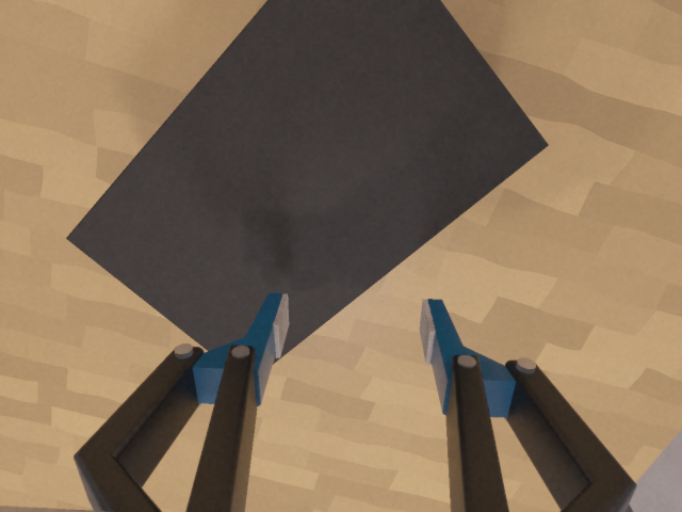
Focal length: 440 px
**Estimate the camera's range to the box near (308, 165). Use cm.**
Approximately 14.7 centimetres.

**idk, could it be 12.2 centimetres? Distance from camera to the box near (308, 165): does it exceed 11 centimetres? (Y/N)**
Y.

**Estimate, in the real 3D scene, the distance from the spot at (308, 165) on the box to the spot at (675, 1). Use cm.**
Approximately 18.2 centimetres.

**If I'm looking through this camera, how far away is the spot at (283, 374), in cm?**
Approximately 28.5 centimetres.

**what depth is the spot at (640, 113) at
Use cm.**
Approximately 21.1 centimetres.

